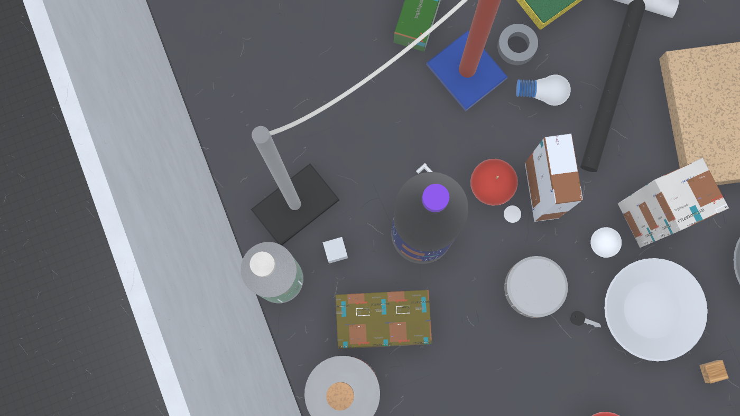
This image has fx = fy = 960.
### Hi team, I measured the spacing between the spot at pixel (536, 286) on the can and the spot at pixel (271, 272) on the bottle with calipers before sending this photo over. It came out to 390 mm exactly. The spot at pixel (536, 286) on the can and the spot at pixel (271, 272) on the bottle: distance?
You said it's 390 mm.

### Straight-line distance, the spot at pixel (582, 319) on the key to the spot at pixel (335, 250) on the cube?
It comes to 363 mm.

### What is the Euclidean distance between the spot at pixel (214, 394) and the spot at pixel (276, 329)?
It comes to 217 mm.

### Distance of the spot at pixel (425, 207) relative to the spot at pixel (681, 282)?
It comes to 476 mm.

